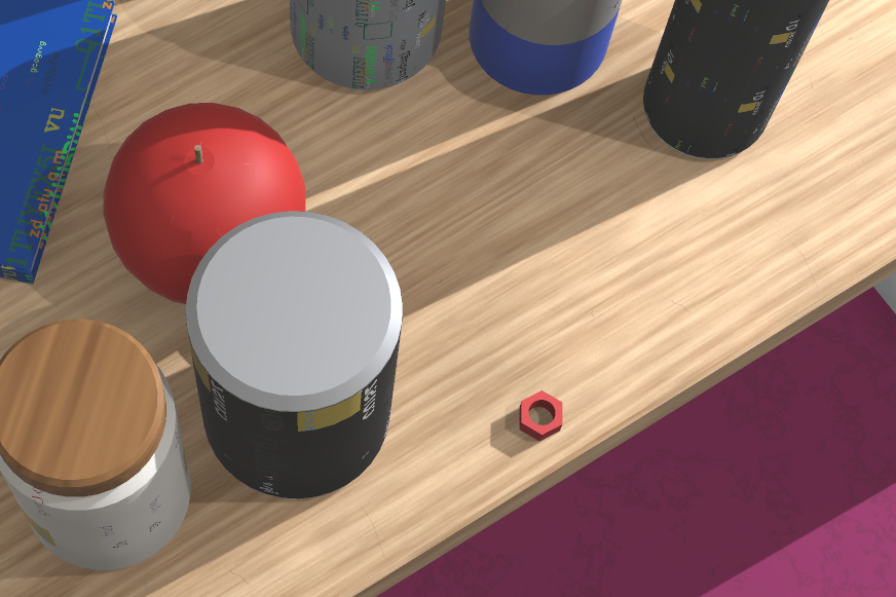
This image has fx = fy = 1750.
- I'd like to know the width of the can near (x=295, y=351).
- 7 centimetres
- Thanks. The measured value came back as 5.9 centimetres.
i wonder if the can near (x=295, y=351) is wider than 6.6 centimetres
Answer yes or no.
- no
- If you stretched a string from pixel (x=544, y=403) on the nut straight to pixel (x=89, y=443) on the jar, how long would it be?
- 17 centimetres
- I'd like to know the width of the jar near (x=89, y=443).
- 5.3 centimetres
